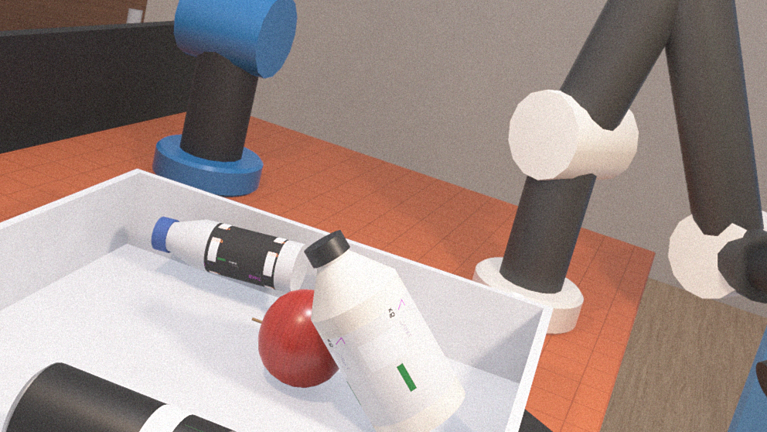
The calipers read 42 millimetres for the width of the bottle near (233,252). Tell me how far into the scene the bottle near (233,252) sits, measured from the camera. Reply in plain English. Depth: 810 millimetres.
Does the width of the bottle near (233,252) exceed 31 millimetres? Yep.
